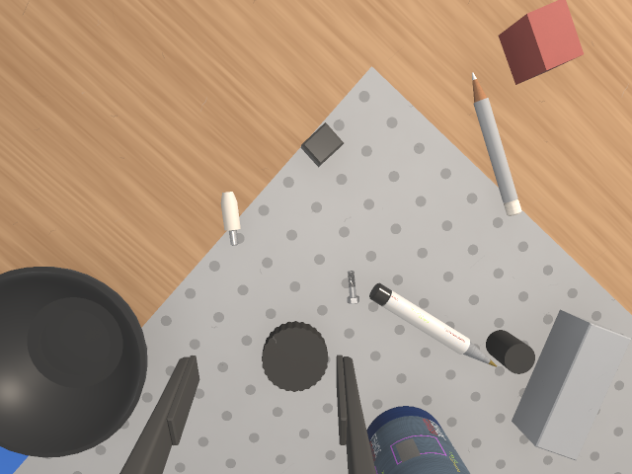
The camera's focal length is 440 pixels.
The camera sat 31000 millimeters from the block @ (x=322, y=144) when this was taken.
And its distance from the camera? That 31000 millimeters doesn't fit this picture. I'd estimate 284 millimeters.
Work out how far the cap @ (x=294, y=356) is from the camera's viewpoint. 309 millimeters
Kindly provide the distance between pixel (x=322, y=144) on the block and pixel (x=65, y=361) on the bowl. 236 millimeters
